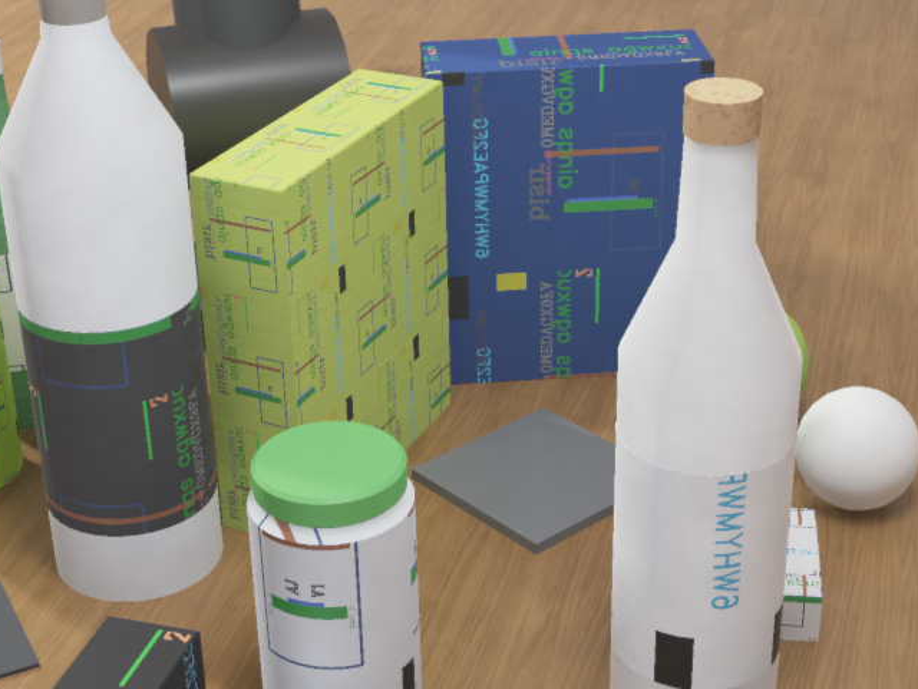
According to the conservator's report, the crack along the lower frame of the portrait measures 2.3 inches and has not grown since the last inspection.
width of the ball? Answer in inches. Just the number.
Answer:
2.6
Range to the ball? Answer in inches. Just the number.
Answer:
36.5
